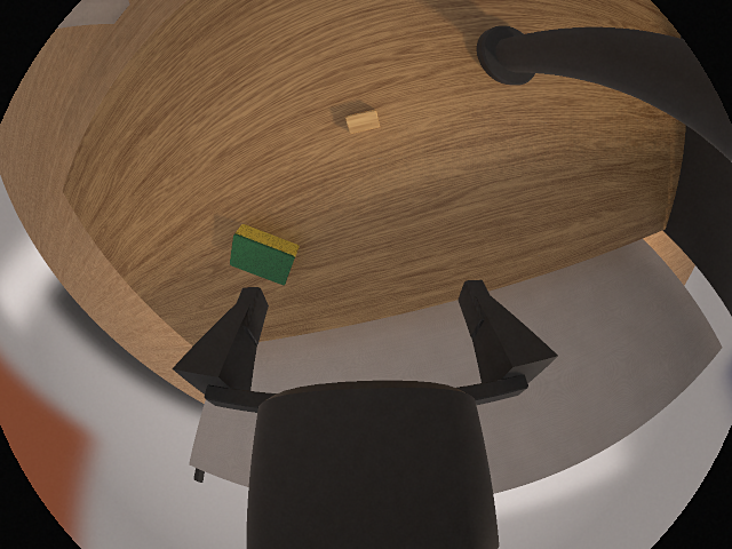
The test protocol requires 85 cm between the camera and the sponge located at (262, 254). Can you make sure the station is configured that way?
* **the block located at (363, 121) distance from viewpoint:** 27 cm
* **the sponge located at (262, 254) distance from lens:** 39 cm
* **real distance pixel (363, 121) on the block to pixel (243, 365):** 30 cm
